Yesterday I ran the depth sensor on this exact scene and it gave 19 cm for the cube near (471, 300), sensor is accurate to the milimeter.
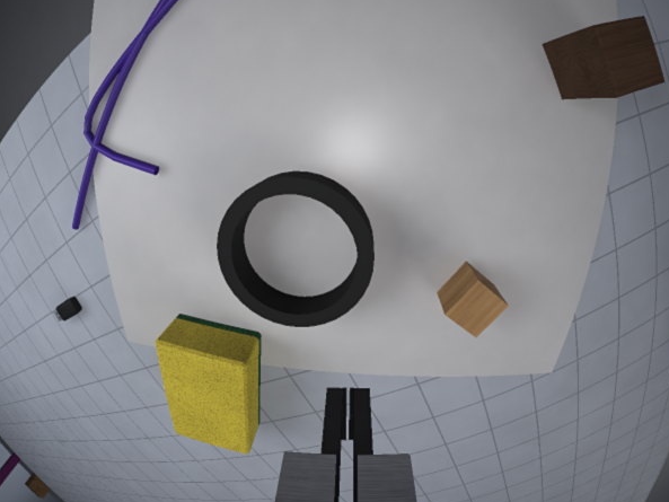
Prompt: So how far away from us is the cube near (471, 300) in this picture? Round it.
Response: 19 cm

